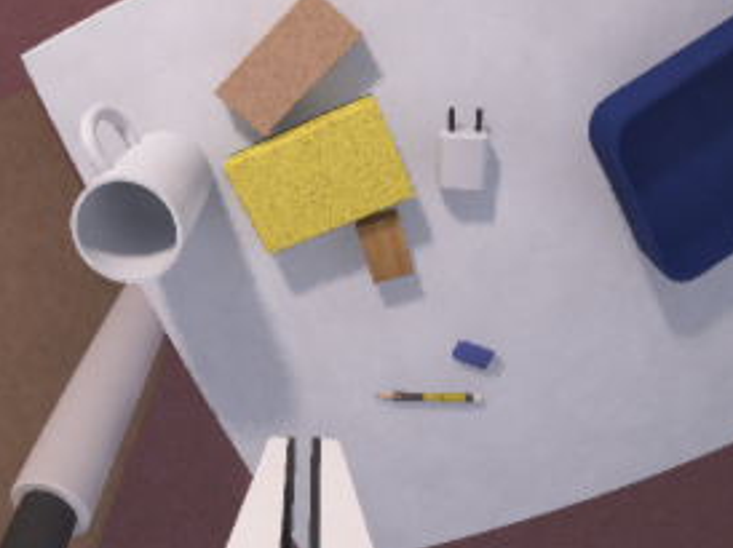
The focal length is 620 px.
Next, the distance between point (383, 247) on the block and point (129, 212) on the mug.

7.1 inches

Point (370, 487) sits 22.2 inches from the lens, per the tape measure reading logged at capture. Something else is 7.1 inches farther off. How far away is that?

29.3 inches

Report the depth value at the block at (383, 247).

17 inches

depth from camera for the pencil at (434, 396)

20 inches

